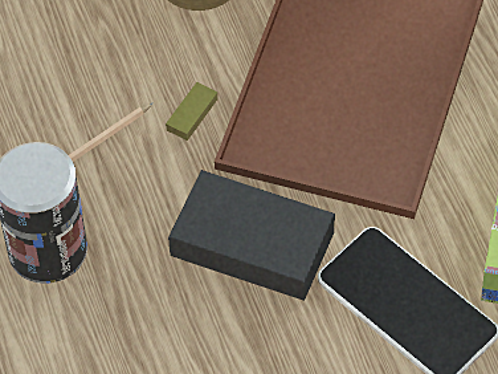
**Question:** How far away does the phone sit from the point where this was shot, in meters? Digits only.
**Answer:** 1.88

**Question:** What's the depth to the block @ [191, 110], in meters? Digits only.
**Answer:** 1.98

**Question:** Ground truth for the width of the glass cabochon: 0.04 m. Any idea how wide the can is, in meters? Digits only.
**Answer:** 0.06

